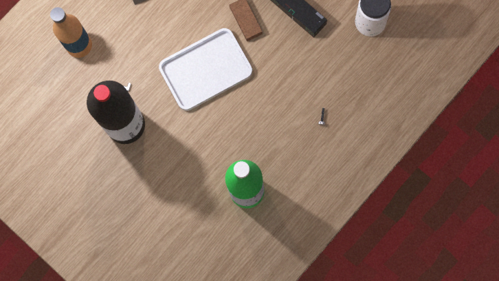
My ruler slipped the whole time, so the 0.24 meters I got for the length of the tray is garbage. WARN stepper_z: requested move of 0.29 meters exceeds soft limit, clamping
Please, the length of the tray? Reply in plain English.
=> Along its longest axis, the tray measures 0.18 meters.
